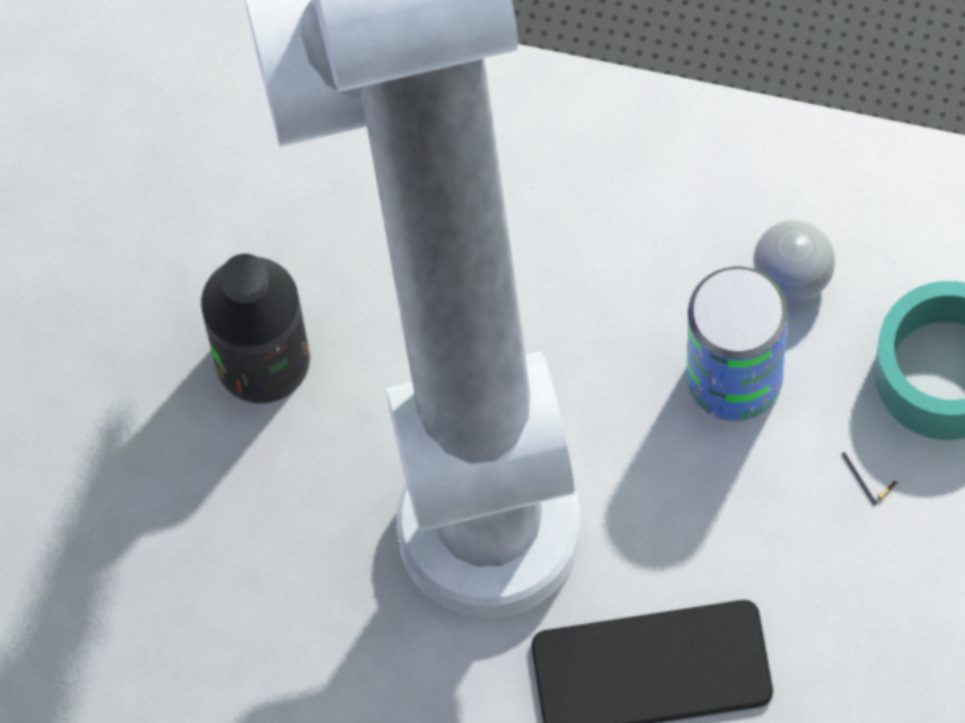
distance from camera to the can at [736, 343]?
approx. 2.86 meters
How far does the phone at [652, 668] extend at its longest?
approx. 0.15 meters
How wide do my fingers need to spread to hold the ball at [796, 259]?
approx. 0.06 meters
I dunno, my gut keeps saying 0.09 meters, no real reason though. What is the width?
approx. 0.06 meters
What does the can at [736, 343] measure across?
approx. 0.06 meters
